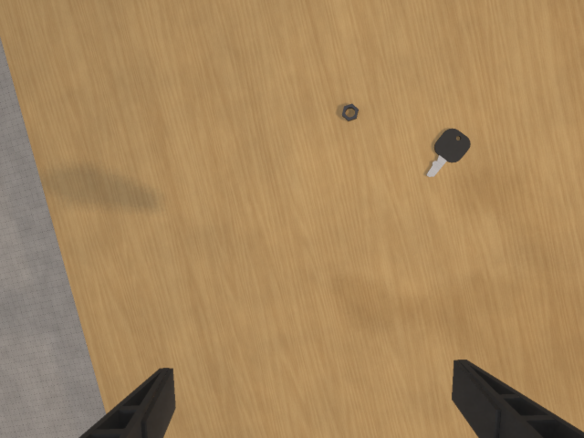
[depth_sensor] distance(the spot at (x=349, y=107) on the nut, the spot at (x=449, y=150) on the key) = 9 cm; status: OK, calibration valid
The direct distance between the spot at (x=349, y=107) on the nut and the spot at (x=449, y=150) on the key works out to 9 cm.
